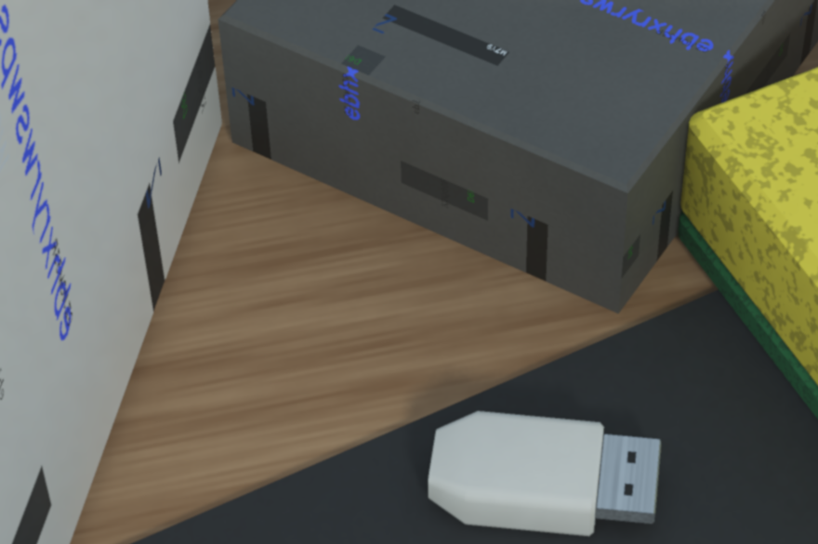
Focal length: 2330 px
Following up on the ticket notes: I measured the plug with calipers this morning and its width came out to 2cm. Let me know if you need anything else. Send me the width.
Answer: 2cm
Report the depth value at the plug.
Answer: That's 40cm.
